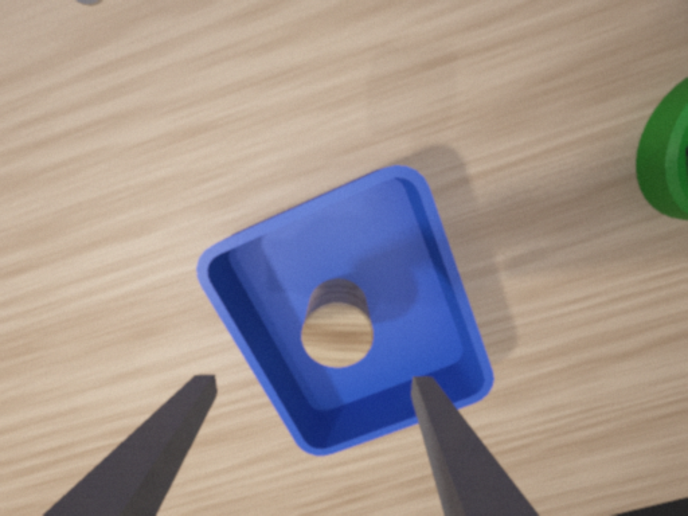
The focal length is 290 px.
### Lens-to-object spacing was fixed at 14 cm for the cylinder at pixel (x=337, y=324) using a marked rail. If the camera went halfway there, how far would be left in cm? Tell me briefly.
Going by the figure you gave, it's 7 cm.

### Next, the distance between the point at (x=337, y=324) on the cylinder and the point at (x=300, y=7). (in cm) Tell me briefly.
15.1 cm

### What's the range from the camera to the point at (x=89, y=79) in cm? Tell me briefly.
Depth: 14.6 cm.

